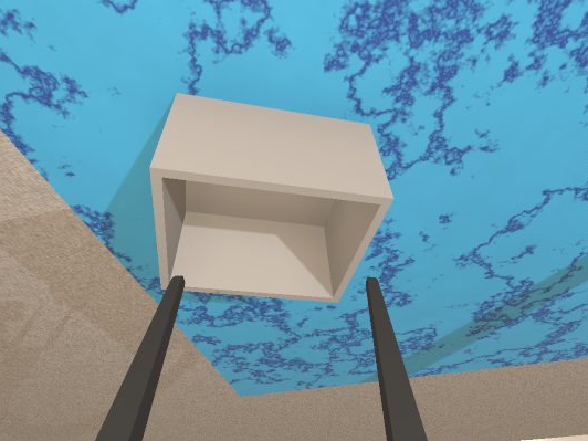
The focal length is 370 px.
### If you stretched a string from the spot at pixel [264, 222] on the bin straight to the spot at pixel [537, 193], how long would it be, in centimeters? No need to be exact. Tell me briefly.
Roughly 24 cm in a straight line.

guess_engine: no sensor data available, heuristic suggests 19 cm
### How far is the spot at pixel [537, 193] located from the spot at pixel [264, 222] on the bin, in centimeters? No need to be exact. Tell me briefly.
Straight line: 24 cm.

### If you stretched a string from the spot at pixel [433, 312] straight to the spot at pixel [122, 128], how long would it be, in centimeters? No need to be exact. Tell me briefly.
~40 cm

